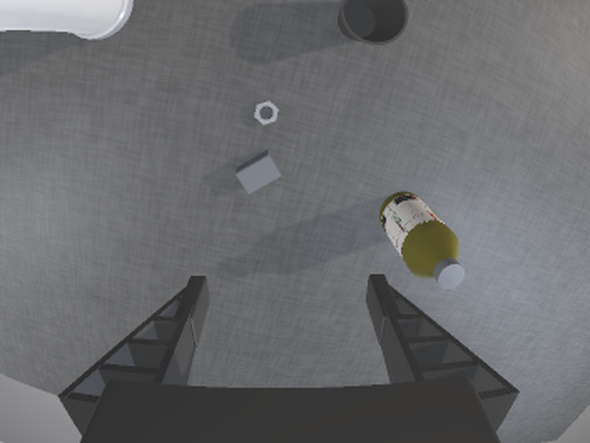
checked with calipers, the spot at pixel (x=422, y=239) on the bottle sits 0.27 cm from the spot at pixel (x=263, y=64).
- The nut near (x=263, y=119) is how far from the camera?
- 0.421 meters.
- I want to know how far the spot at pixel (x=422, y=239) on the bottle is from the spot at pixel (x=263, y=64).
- Roughly 0.268 meters. The 0.27 cm figure must have the wrong number or unit.
